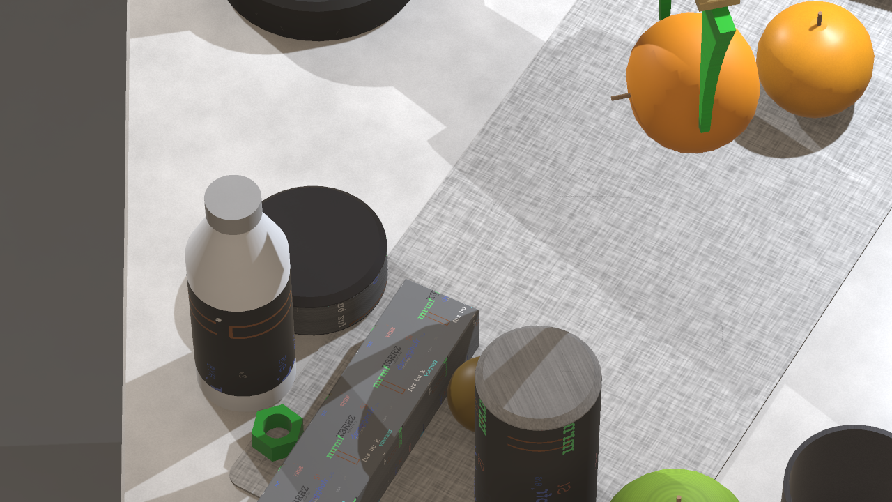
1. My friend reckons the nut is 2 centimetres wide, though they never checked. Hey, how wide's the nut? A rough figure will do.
3 centimetres
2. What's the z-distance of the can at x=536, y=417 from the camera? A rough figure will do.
203 centimetres
